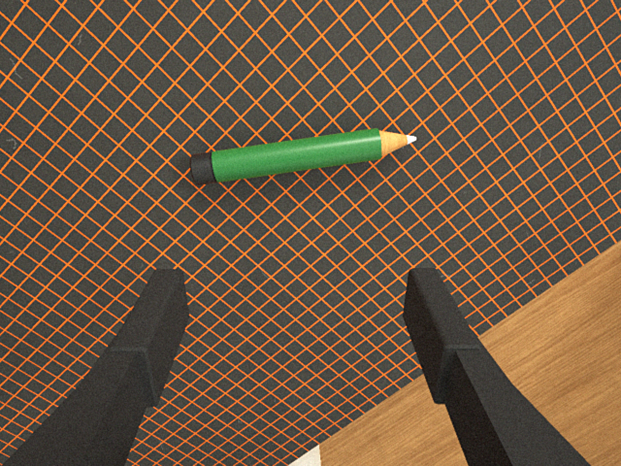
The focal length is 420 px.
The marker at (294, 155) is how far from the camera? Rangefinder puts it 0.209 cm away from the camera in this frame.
About 0.209 metres, going by the photo. Is 0.209 cm a typo?
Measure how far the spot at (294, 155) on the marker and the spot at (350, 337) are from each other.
Just about 0.133 metres.
